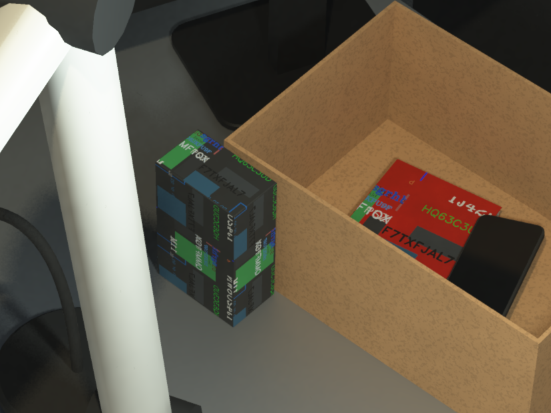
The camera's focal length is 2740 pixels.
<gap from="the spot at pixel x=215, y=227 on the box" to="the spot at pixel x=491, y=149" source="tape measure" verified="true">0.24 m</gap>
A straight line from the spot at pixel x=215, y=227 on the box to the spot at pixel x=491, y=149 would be 0.24 m long.
